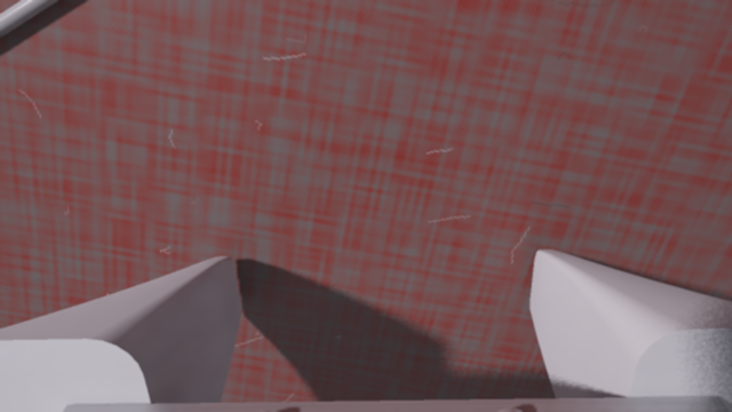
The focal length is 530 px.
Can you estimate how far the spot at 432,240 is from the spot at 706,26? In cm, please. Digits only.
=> 7.2
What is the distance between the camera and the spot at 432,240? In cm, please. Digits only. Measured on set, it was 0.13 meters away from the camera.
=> 13
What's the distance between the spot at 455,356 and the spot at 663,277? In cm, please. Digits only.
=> 5.7
